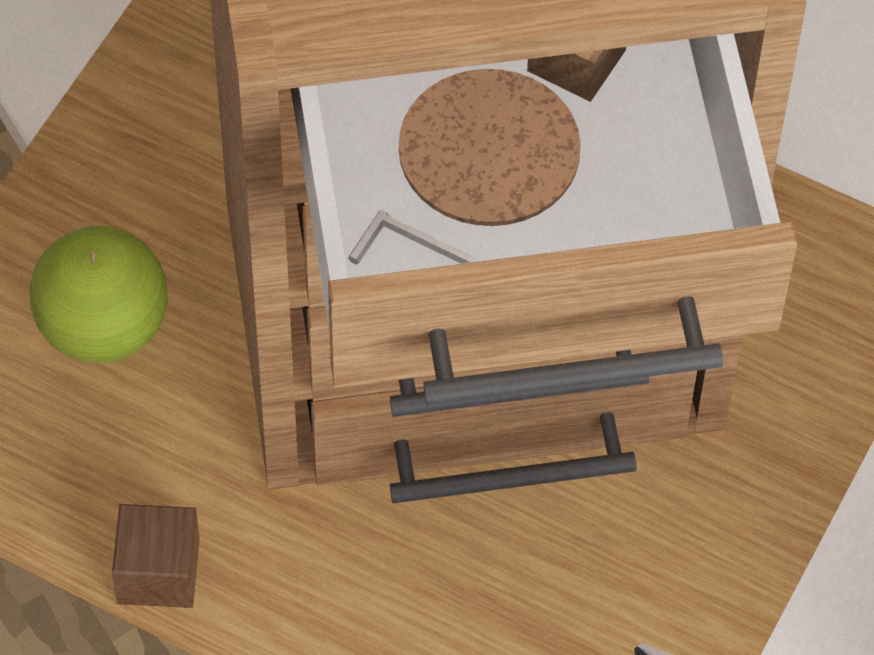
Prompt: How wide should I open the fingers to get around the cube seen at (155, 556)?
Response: 5cm

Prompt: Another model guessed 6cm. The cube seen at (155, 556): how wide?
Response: 5cm

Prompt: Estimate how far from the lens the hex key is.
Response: 153cm

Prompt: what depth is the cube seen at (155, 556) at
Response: 176cm

